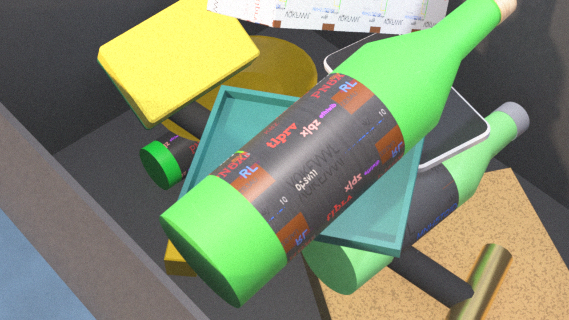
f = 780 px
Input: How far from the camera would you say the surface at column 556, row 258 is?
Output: I'd say 25.8 in.
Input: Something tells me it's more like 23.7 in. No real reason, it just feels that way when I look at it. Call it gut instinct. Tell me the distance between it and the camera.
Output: It's roughly 25.8 in from the lens.
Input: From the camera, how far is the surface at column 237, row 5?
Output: About 21.7 in from the camera.
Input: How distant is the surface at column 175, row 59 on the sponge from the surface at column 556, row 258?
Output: The distance is about 14 in.
